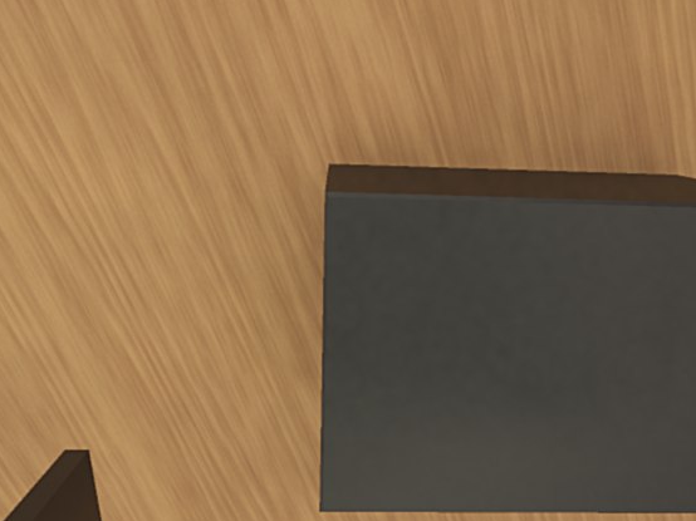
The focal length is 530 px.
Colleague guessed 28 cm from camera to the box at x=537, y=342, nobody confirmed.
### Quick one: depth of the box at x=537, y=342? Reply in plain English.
It's about 10.8 cm away.

